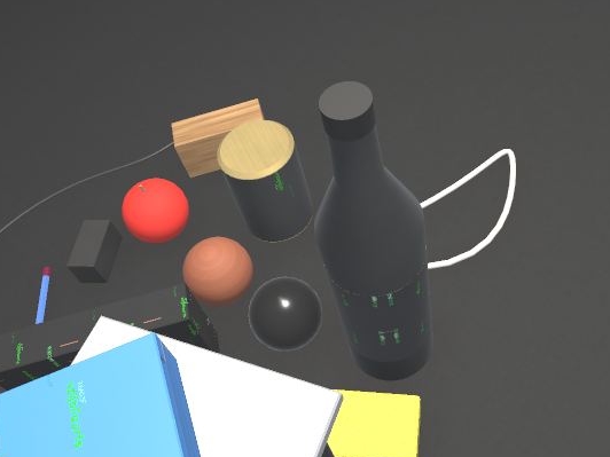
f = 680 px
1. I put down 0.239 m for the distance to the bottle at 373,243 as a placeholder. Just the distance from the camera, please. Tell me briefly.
0.431 m from the camera.
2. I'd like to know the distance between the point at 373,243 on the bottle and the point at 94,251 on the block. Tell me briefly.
Looks like 0.37 m.
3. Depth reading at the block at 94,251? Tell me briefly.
0.696 m or so.
